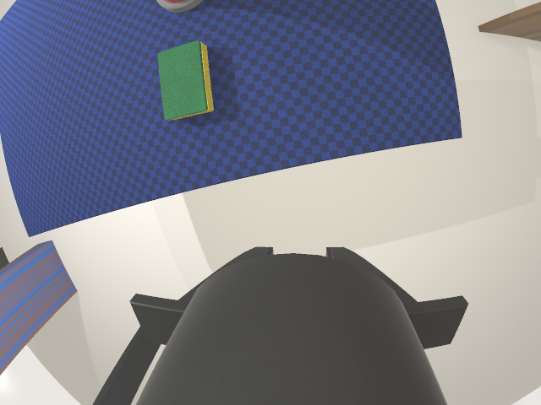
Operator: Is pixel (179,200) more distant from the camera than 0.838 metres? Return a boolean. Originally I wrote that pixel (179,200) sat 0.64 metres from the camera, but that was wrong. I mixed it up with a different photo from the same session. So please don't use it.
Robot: true
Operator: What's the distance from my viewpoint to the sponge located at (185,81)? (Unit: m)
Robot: about 0.305 metres
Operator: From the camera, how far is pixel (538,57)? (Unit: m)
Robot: about 0.682 metres
